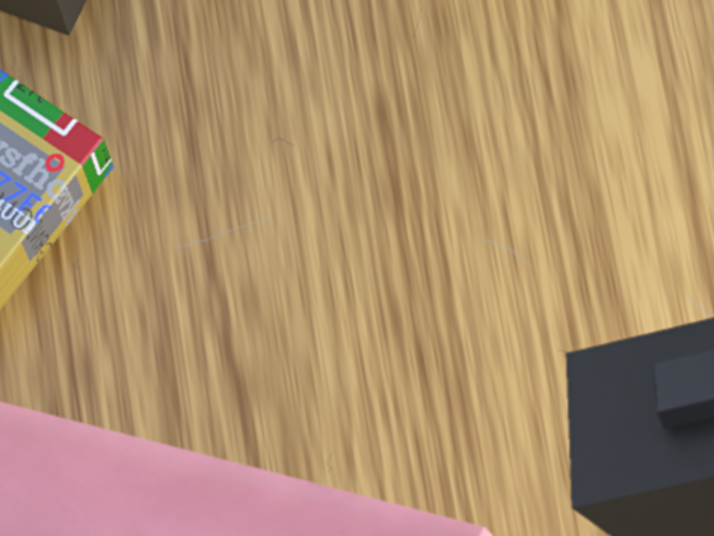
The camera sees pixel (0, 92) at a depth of 0.98 m.
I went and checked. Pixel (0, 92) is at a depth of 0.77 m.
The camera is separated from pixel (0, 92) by 0.77 m.
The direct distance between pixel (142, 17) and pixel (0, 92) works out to 0.05 m.
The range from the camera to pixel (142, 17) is 0.8 m.
